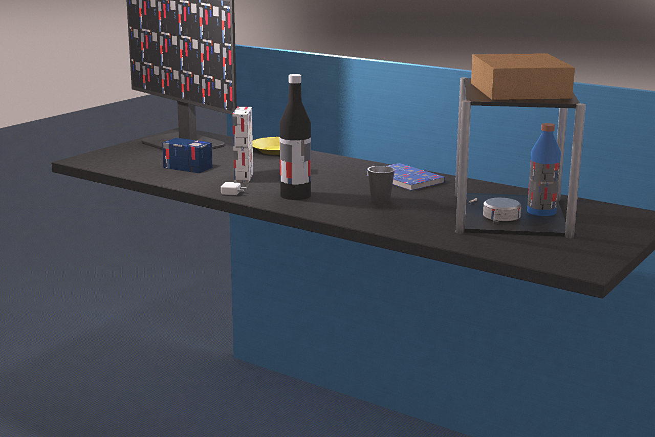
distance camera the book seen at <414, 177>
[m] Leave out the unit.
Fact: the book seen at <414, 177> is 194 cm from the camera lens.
1.94
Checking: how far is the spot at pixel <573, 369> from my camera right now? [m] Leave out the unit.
2.17
